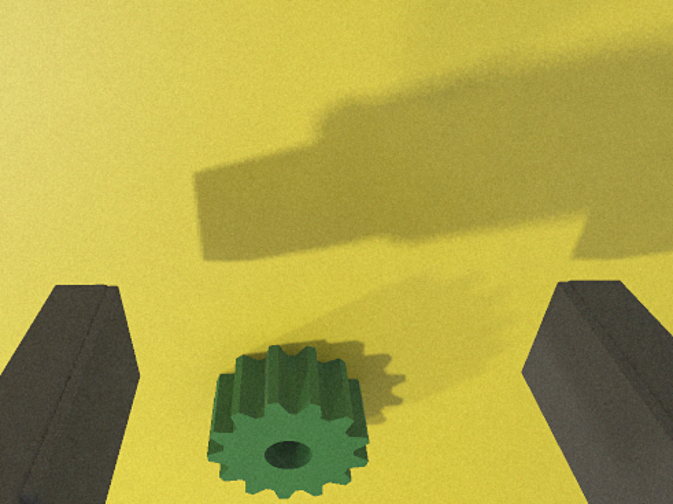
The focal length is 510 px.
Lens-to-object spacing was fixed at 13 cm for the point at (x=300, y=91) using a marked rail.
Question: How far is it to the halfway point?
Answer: 6.5 cm

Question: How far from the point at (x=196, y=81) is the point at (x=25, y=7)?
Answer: ~4.1 cm

